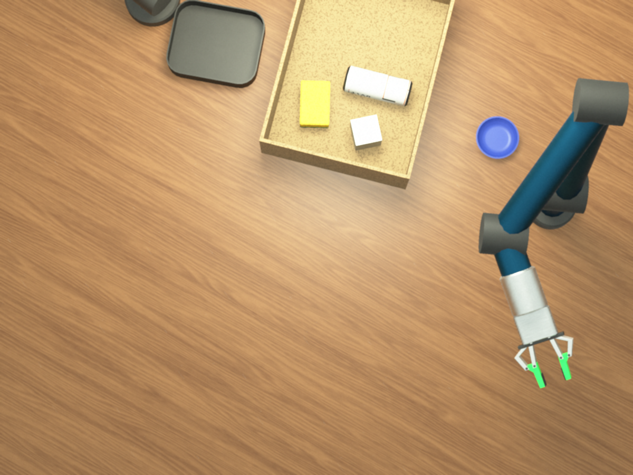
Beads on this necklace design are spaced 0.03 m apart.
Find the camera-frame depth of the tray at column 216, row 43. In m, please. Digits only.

2.93

